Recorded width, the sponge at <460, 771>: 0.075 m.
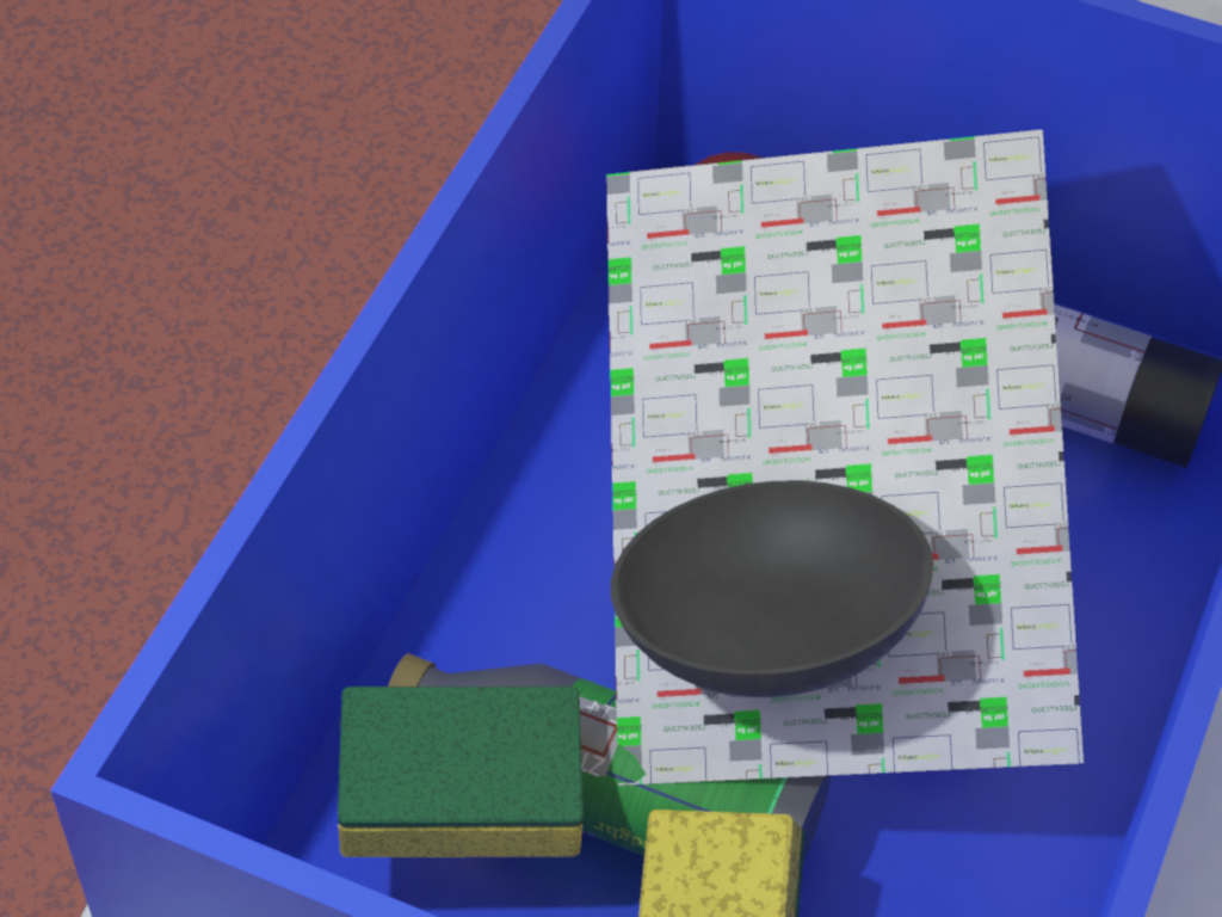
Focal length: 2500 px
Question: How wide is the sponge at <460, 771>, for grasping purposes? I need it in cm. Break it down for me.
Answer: Physical size = 7.5 cm (your figure)
No estimate is needed, so the answer is 7.5 cm.
